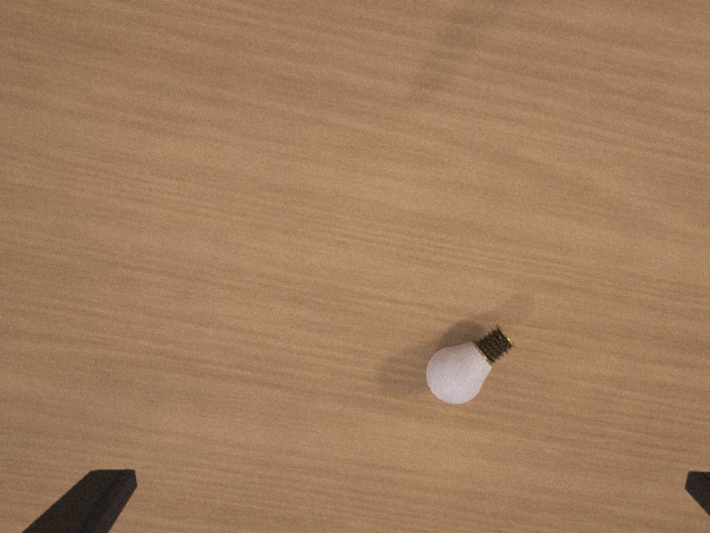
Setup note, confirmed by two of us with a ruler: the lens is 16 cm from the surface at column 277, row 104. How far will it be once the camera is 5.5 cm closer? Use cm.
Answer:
10.5 cm
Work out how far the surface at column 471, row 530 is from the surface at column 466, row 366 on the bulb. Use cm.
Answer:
9.8 cm
